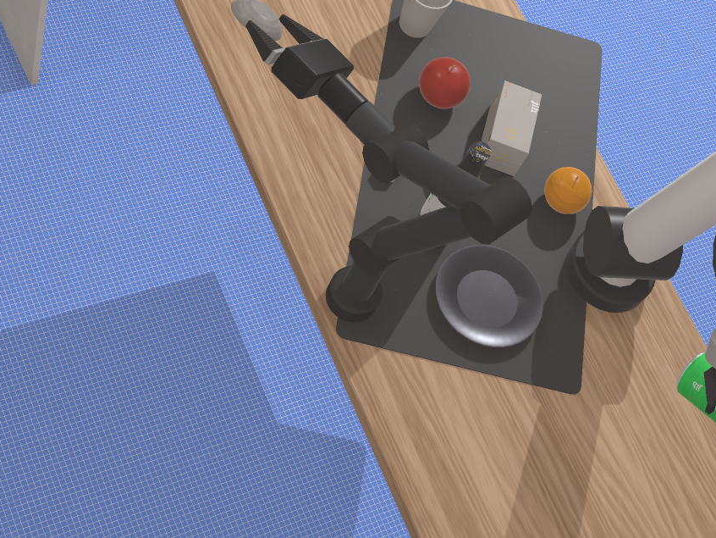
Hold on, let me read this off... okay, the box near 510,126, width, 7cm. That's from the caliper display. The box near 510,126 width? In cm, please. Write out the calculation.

Physical size = 7.0 cm (your figure)
So the width is 7.0 cm.
